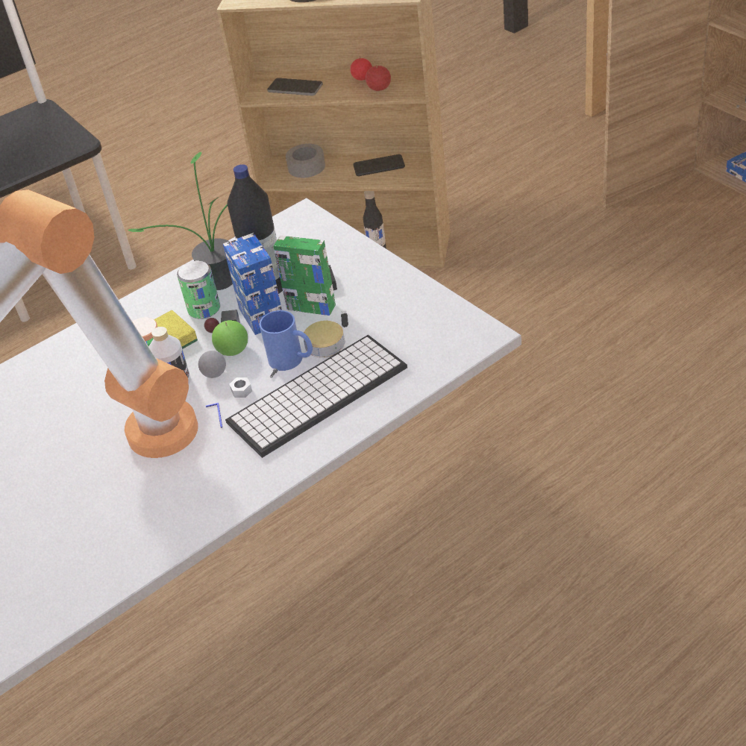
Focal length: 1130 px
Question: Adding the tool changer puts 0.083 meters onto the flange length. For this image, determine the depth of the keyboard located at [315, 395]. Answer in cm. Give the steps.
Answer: Real size ≈ 35.6 cm
Edge pixels: (242, 439), (389, 351)
Size in pixels = √((389 - 242)² + (439 - 351)²) = 171 px
Distance = focal length × real size / size in pixels = 1130 × 35.6 / 171 = 235.3 cm
